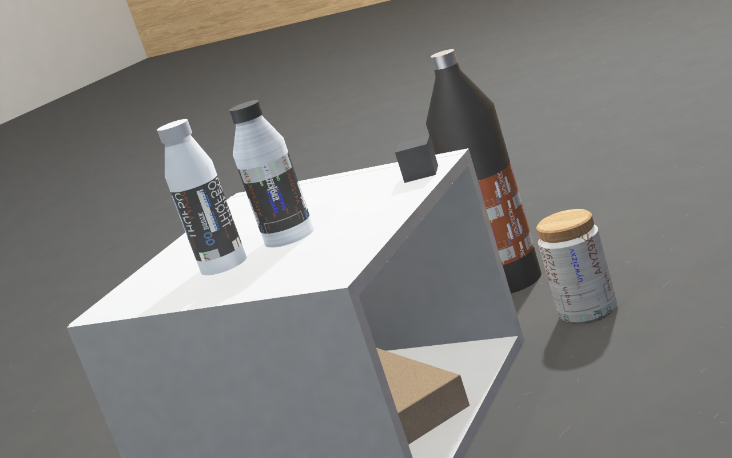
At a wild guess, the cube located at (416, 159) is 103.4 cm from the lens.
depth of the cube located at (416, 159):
119 cm.
